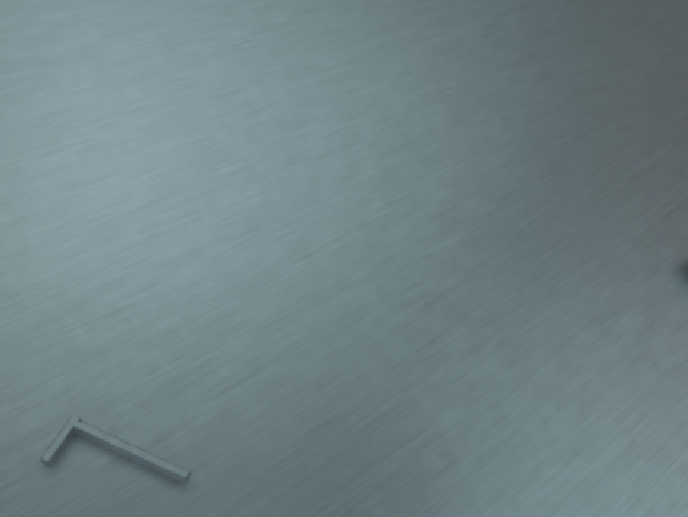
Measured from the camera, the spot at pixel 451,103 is 41.2 cm away.
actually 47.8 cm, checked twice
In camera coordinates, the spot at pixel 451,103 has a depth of 47.8 cm.
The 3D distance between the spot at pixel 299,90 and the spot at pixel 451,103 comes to 9.5 cm.
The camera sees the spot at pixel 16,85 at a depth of 41.4 cm.
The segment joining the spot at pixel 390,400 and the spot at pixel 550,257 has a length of 13.2 cm.
